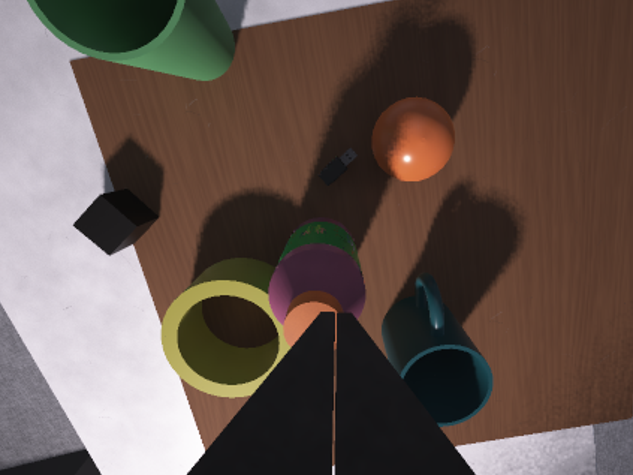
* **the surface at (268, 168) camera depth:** 26 centimeters
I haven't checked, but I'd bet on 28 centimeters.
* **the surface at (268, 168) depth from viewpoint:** 26 centimeters
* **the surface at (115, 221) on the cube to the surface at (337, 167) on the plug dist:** 17 centimeters
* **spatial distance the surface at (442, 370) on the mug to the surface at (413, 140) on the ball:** 20 centimeters
